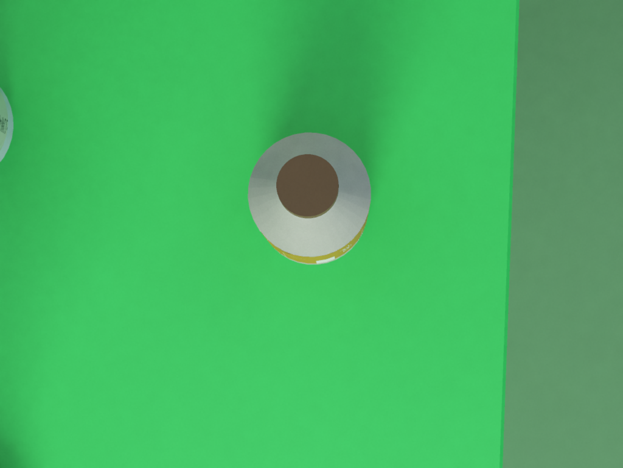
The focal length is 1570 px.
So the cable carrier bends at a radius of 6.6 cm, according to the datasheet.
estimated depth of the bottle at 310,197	75 cm
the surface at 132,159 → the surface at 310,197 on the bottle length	19 cm
